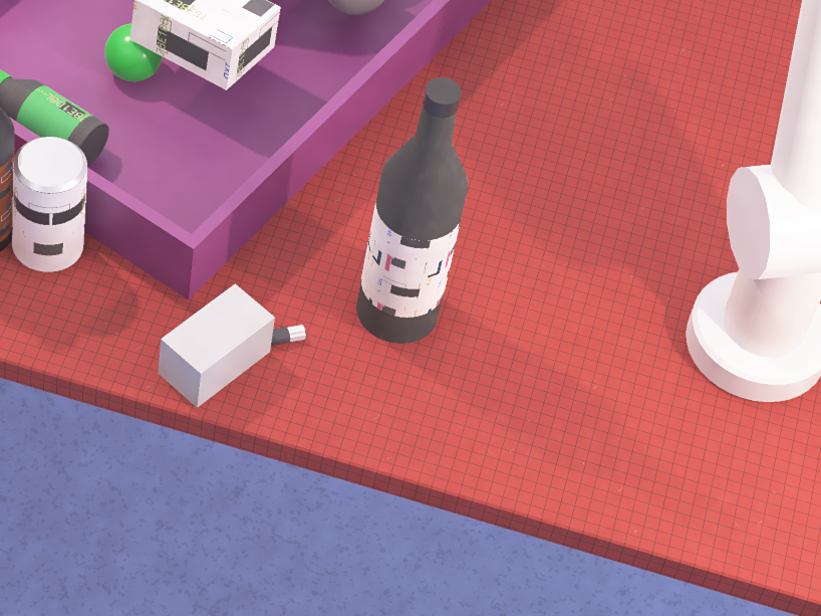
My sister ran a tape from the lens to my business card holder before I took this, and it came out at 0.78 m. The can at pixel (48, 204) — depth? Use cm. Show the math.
True size ≈ 6.4 cm
Edges: (13, 203), (85, 205)
Size in the image = √((85 − 13)² + (205 − 203)²) = 72 px
Focal length ≈ 2510 px
Distance = focal length × true size ÷ size in the image = 2510 × 6.4 ÷ 72 = 223.1 cm
